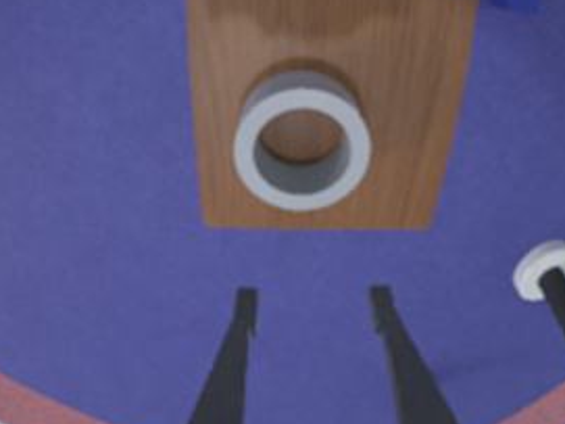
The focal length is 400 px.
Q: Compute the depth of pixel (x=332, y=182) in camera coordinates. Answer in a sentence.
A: The camera depth at pixel (x=332, y=182) is 32.1 centimeters.
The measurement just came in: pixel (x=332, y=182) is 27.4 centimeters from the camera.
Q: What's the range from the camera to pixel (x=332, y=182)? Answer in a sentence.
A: The camera is separated from pixel (x=332, y=182) by 27.4 centimeters.
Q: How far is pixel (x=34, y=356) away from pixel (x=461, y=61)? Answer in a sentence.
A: Measured in 3D, the distance from pixel (x=34, y=356) to pixel (x=461, y=61) is 65.7 centimeters.
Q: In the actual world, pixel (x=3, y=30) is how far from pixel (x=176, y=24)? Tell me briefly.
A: Straight-line distance, pixel (x=3, y=30) to pixel (x=176, y=24): 14.8 centimeters.
